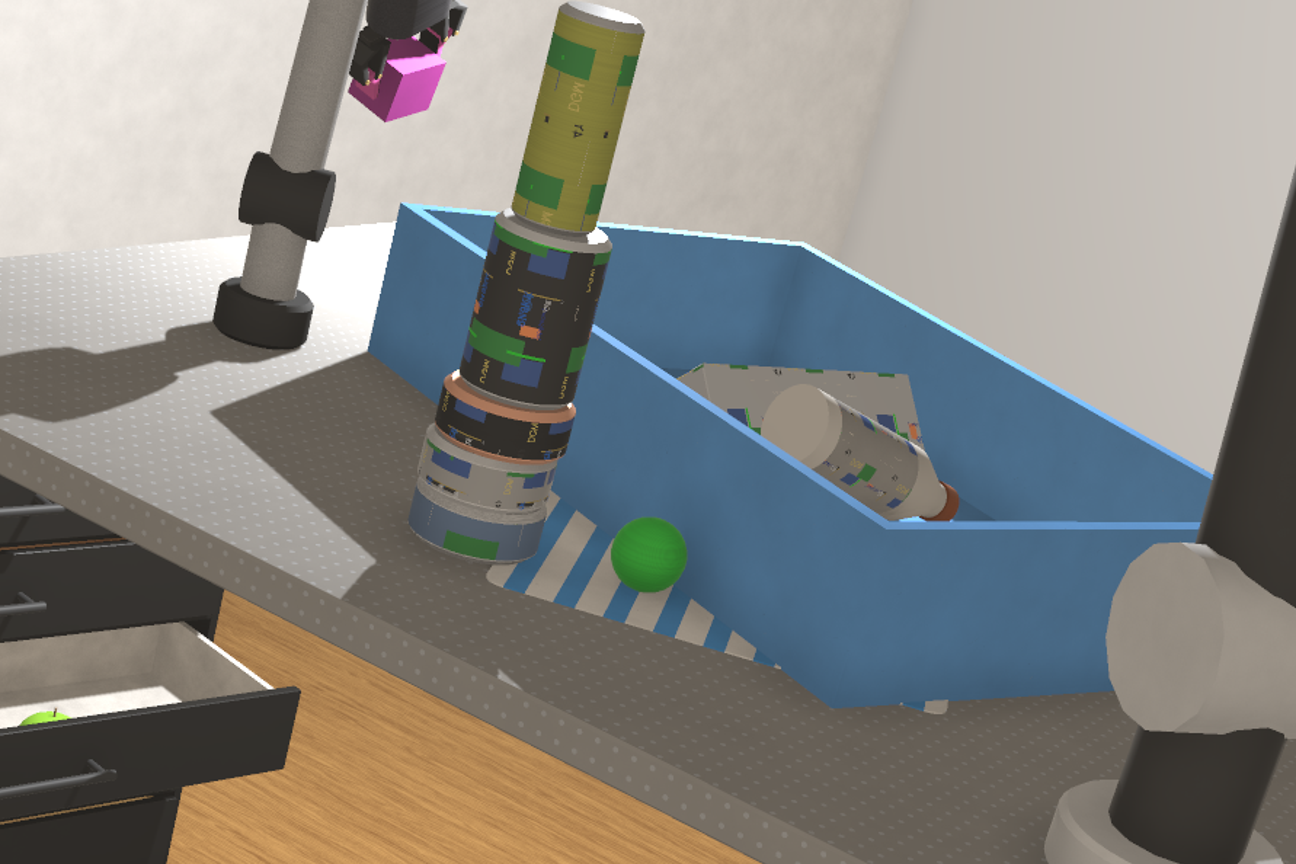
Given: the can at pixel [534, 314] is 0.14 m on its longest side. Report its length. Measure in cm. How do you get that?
Actual size ≈ 14.0 cm (as stated)
Answer: 14.0 cm
